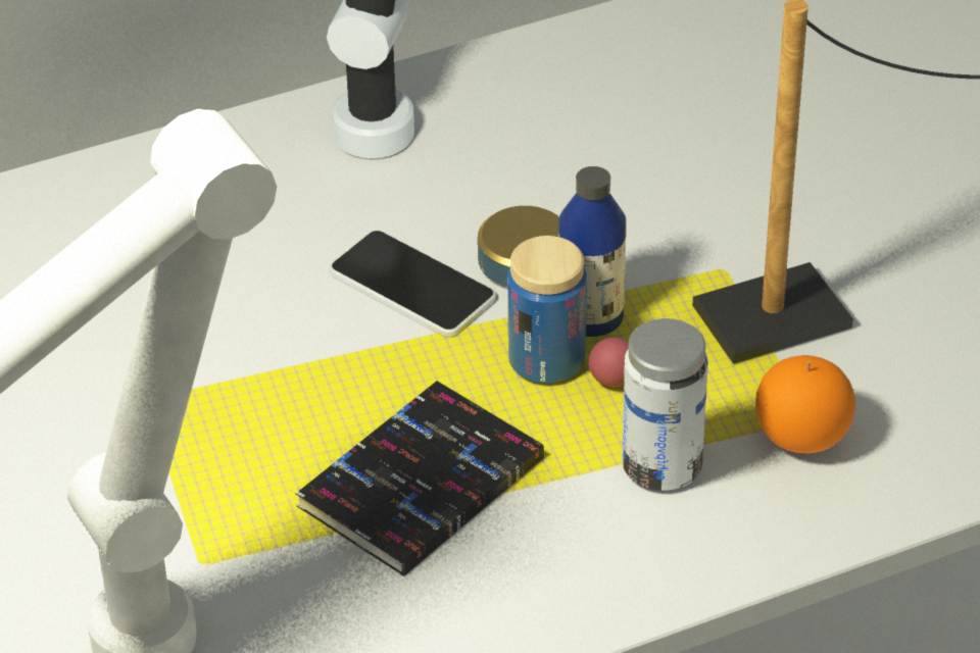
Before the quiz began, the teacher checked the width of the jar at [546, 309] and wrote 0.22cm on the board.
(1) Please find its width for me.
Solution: 0.22cm can't be right. It looks like about 7cm.
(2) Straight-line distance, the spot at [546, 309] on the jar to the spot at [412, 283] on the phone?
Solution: Roughly 19cm.
